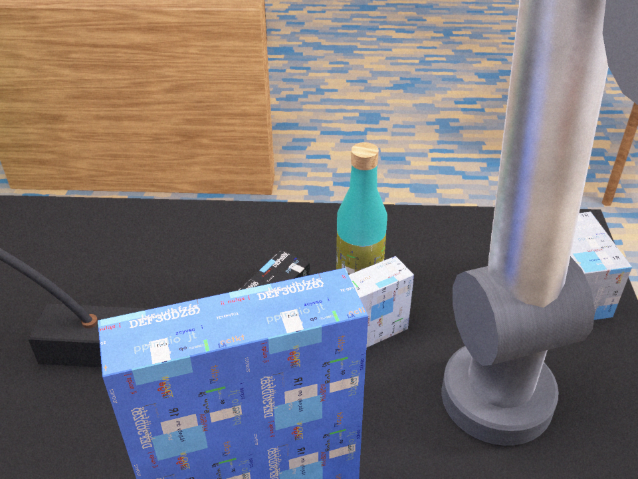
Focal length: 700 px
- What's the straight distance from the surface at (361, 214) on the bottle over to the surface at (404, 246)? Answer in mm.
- 211 millimetres or so.
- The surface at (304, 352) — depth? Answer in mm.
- Looks like 509 millimetres.
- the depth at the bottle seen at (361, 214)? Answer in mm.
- Maybe 814 millimetres.
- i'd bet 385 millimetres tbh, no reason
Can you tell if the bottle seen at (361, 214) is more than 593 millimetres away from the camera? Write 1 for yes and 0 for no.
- 1
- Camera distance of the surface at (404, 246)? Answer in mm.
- Around 1008 millimetres.
